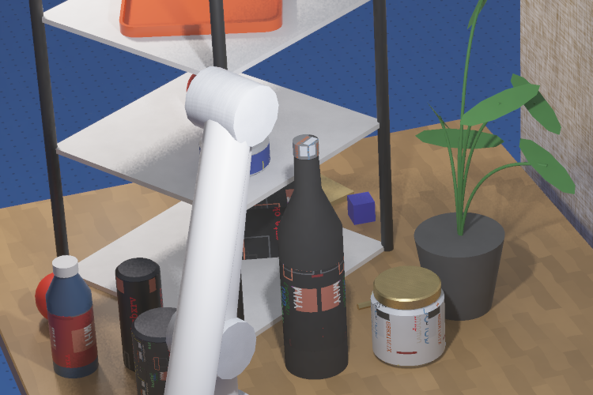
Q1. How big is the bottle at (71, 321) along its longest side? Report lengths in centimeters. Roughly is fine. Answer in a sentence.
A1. The overall length of the bottle at (71, 321) works out to 15 centimetres.

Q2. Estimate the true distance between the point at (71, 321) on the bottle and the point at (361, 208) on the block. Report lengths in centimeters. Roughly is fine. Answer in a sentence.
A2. The point at (71, 321) on the bottle and the point at (361, 208) on the block are 49 centimetres apart.

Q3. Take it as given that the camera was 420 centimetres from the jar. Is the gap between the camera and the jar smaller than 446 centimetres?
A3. yes

